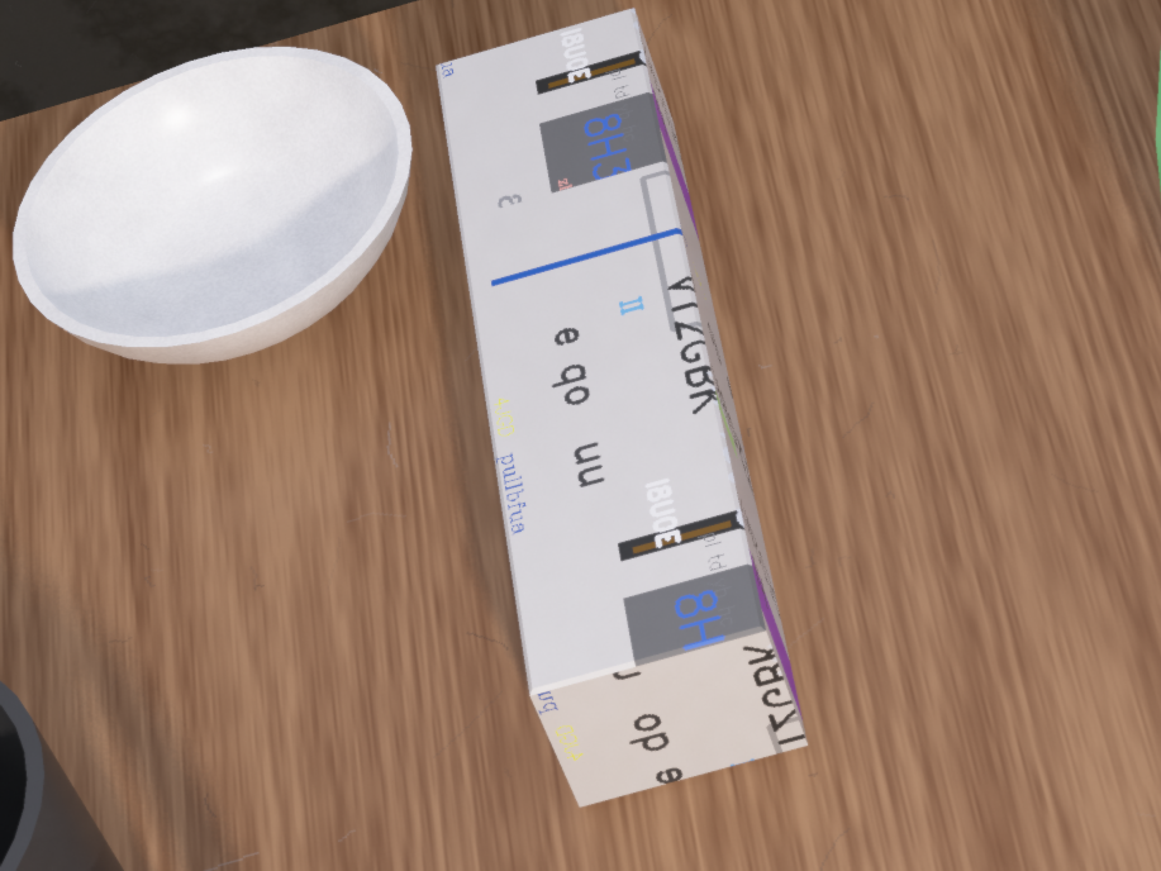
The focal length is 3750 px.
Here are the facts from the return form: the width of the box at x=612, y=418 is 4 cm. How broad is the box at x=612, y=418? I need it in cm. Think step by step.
True size = 4.0 cm (as stated)
There's nothing to calculate: the width is 4.0 cm.
